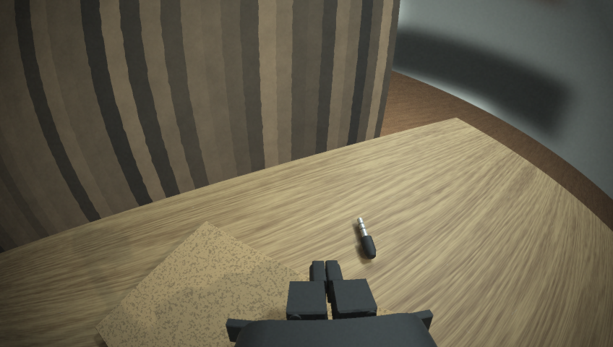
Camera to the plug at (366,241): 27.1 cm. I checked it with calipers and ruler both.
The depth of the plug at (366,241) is 27.1 cm.
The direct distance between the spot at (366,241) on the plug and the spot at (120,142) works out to 63.7 cm.
